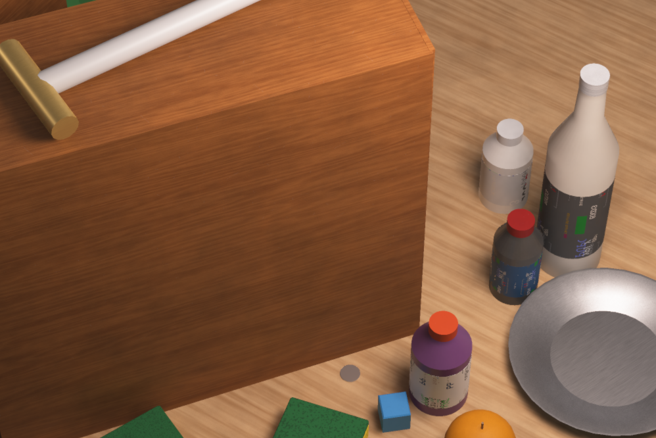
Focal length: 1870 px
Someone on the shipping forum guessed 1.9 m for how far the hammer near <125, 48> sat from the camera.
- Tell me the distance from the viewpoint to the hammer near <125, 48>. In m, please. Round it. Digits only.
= 1.7
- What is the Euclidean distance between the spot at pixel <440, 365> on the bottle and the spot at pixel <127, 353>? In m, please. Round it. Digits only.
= 0.3
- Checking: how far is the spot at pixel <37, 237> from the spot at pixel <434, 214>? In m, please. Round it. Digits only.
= 0.6
